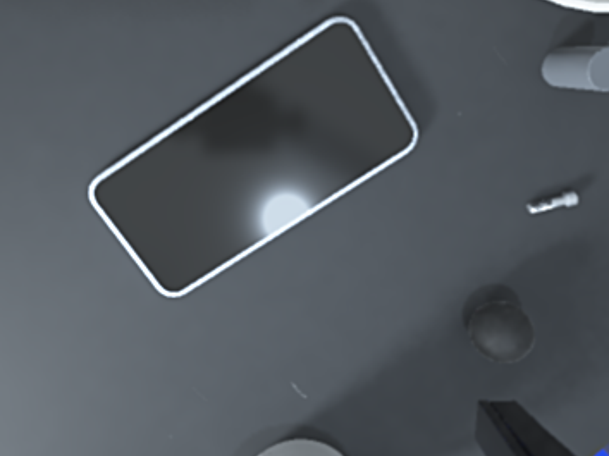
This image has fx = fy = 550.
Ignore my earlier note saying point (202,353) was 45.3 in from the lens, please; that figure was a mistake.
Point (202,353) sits 12.4 in from the camera.
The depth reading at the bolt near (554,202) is 11.8 in.
